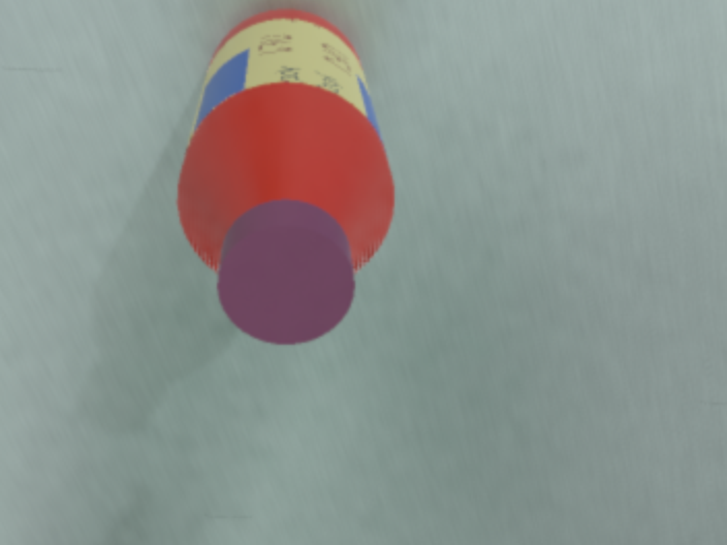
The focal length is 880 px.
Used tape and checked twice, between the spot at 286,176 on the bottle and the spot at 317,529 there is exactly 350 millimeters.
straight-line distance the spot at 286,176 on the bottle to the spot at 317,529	350 millimeters
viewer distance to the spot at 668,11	418 millimeters
